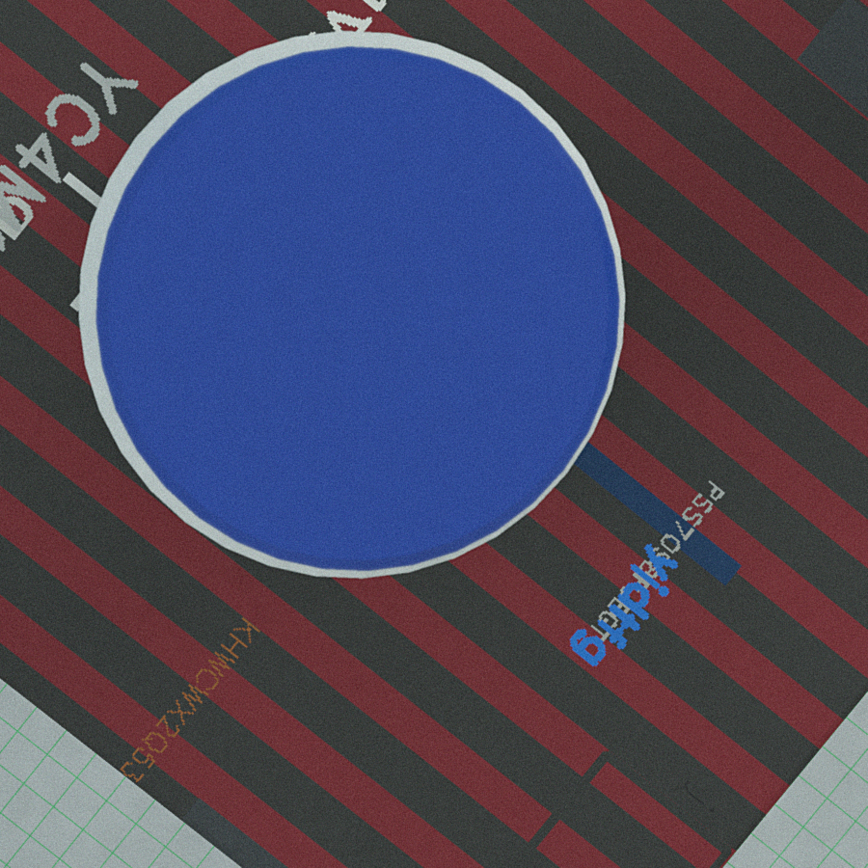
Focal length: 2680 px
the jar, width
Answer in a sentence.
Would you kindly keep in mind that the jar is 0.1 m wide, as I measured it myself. Edge to edge, the jar spans 0.1 m.
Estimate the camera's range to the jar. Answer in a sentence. Along the camera's viewing axis, the jar is 0.474 m out.
